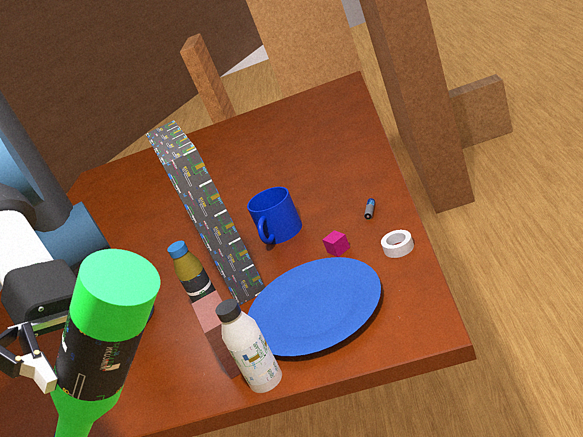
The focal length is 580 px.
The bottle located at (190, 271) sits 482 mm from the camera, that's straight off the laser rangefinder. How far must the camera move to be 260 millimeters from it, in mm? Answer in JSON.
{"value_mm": 222}
